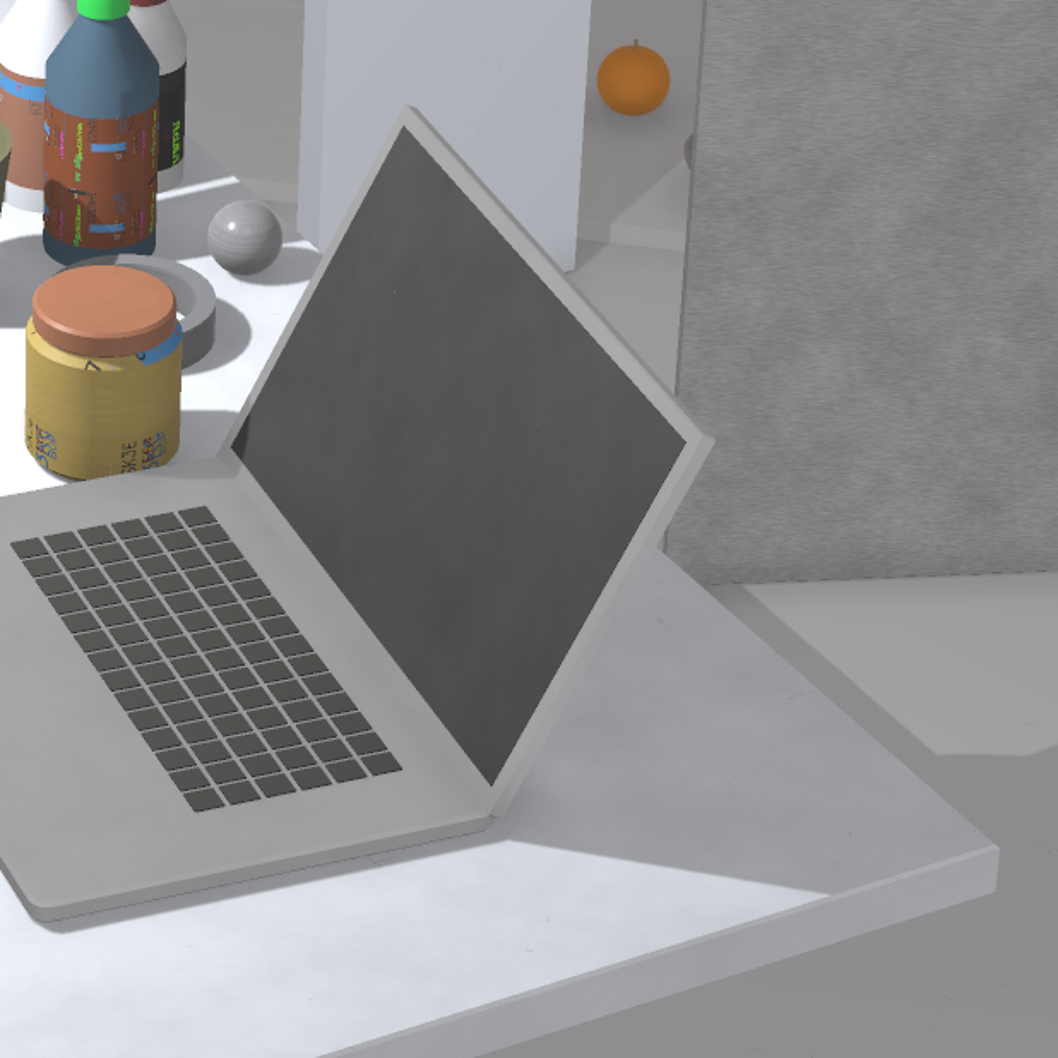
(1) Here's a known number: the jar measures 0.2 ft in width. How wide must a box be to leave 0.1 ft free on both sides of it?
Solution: That comes to 0.4 ft.
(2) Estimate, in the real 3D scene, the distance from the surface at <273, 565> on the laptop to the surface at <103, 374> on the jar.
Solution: Taking depth into account, the surface at <273, 565> on the laptop and the surface at <103, 374> on the jar are 0.3 ft apart.
